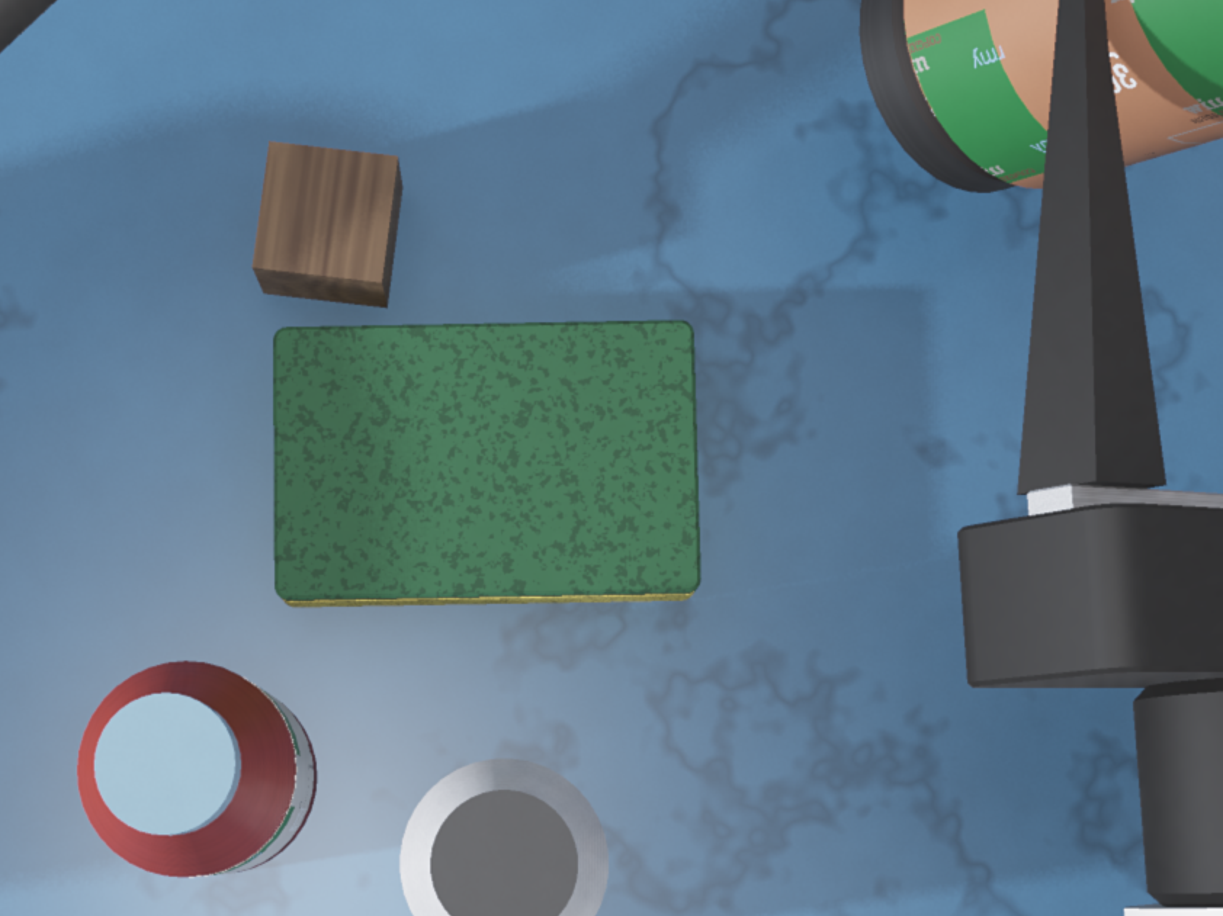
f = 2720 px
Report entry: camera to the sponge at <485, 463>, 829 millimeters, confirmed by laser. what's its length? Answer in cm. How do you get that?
Distance from the camera ≈ 82.9 cm (as stated)
Opposite edges: (273, 467), (697, 460)
Size in pixels = sqrt((697 - 273)^2 + (467 - 460)^2) = 424 px
Actual size = distance from the camera * size in pixels / focal length = 82.9 * 424 / 2720 = 12.9 cm
